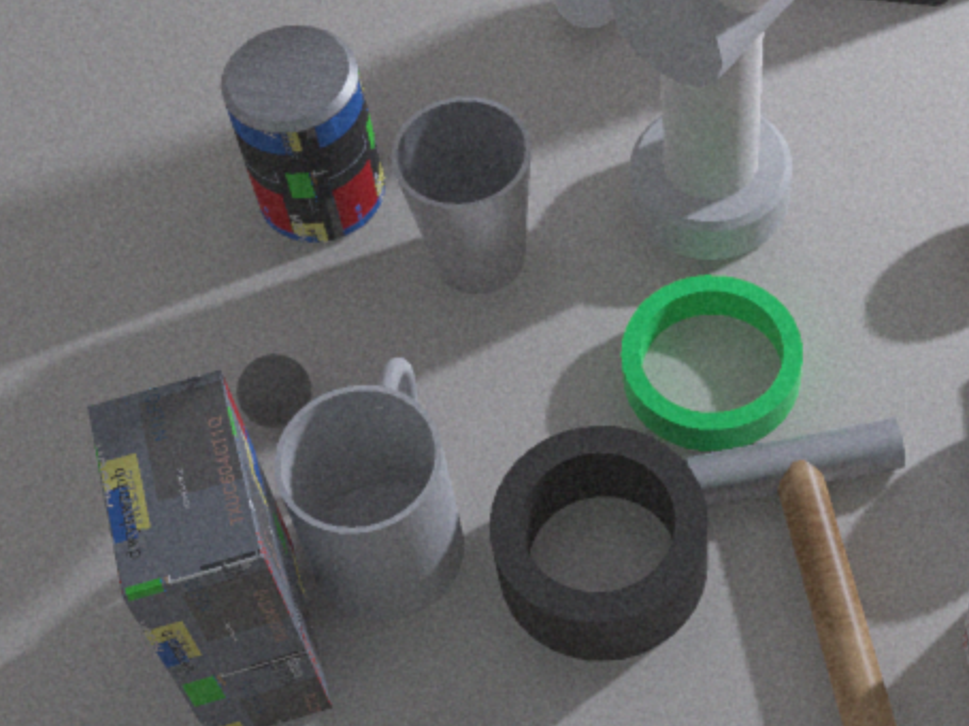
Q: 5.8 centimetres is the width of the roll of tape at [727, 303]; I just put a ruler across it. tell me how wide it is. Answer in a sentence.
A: The roll of tape at [727, 303] measures 5.8 centimetres across.
